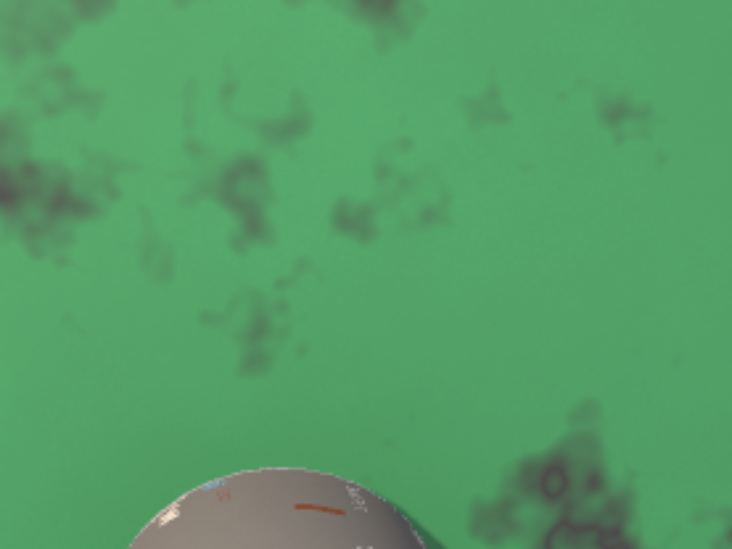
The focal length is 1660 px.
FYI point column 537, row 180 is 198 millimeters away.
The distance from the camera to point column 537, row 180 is 198 millimeters.
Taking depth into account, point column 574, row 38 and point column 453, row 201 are 24 millimeters apart.
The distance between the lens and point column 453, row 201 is 197 millimeters.
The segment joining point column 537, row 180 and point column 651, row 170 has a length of 14 millimeters.
